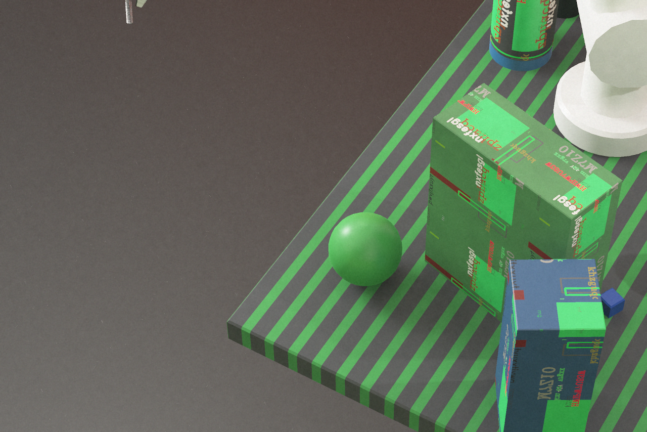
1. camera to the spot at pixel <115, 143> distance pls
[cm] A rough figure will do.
about 287 centimeters
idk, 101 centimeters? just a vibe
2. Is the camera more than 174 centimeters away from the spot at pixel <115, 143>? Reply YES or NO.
YES
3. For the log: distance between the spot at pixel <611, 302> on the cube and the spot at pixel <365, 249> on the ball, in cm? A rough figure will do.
about 24 centimeters
